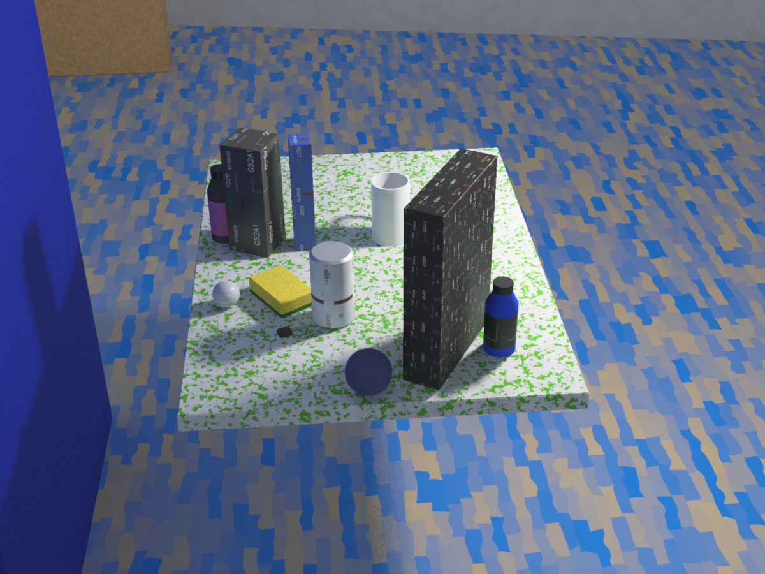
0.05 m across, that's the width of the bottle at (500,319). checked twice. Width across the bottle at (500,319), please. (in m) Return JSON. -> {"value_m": 0.05}
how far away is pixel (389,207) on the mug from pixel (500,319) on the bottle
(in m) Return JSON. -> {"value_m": 0.38}
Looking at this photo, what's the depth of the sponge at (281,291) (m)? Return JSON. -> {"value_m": 1.83}
